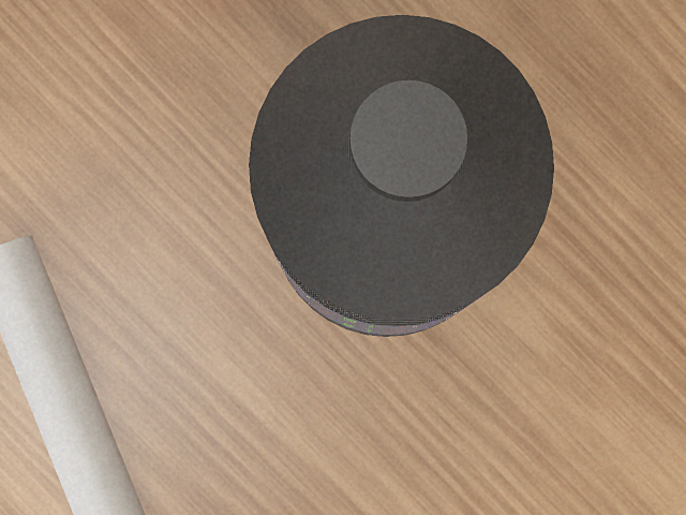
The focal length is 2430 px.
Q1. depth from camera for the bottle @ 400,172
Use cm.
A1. ~62.1 centimetres

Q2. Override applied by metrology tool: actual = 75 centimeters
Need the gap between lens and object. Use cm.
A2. 75 centimetres

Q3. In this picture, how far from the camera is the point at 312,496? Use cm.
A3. ~111.9 centimetres

